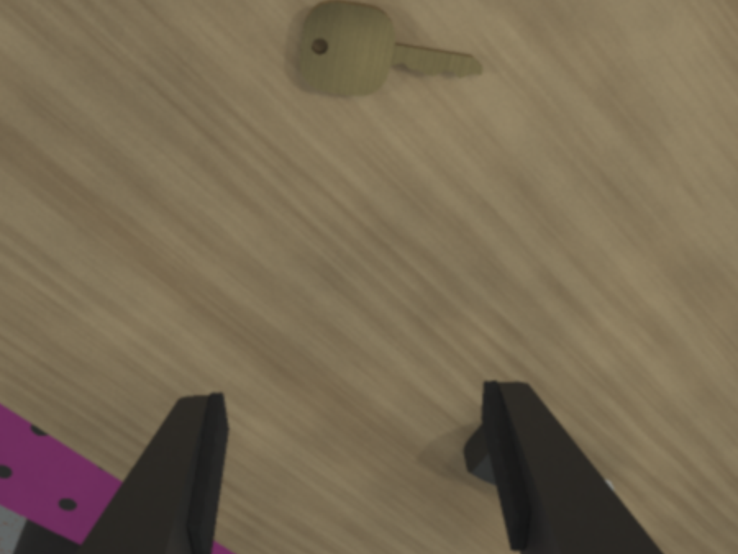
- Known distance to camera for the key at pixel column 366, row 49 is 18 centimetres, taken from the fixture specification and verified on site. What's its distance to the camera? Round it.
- From what you told me, 18 centimetres.
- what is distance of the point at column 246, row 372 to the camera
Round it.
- The camera is 23 centimetres from the point at column 246, row 372.
